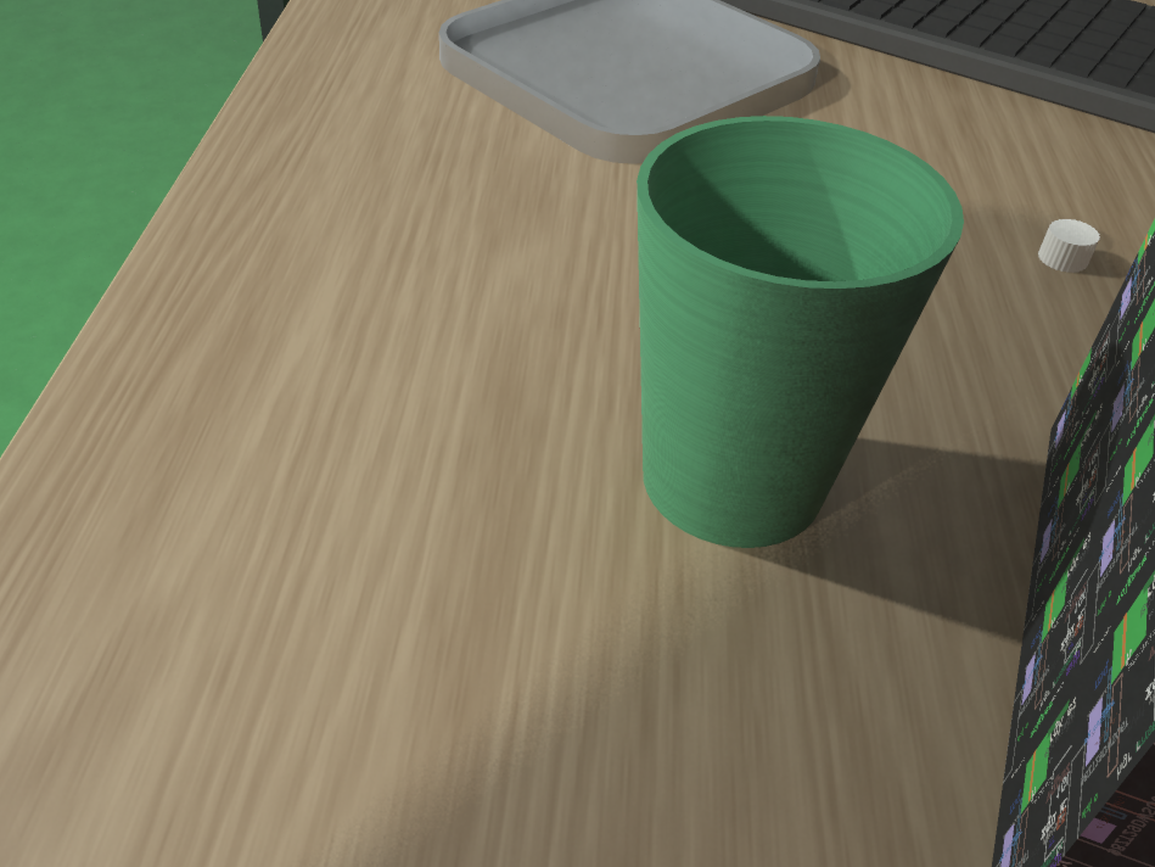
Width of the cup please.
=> 7.8 centimetres
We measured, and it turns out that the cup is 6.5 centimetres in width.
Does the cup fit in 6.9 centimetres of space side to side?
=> yes
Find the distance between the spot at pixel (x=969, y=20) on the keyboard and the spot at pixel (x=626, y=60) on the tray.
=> 16.3 centimetres
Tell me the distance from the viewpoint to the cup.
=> 24.4 centimetres
